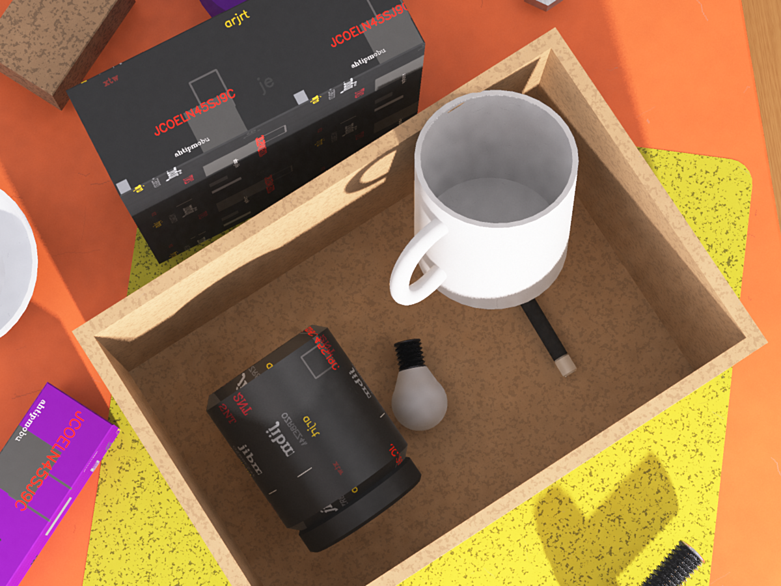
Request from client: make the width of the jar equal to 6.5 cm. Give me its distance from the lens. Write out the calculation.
True size: about 8.0 cm
Endpoints: (255, 481), (376, 398)
Size in the image = sqrt((376 - 255)^2 + (481 - 398)^2) = 147 px
Focal length: about 2110 px
Depth = focal length * true size / size in the image = 2110 * 8.0 / 147 = 114.8 cm
